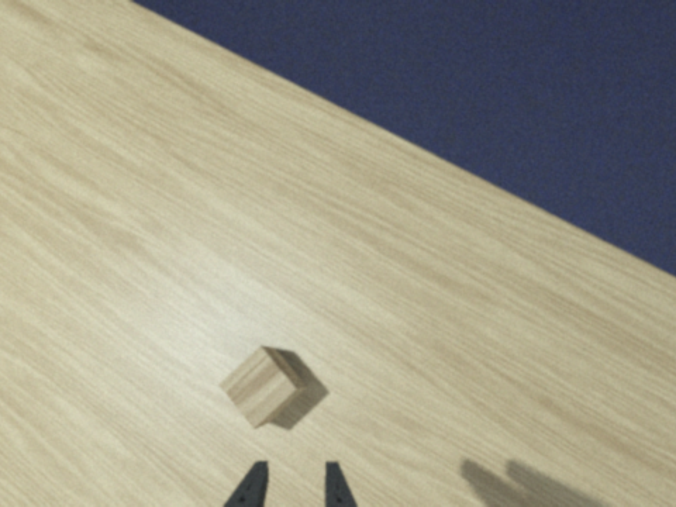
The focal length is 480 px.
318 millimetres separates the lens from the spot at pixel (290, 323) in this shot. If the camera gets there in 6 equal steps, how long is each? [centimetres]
5.3

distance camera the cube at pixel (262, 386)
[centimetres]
27.7

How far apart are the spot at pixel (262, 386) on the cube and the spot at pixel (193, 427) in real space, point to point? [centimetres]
6.9

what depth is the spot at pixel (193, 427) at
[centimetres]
31

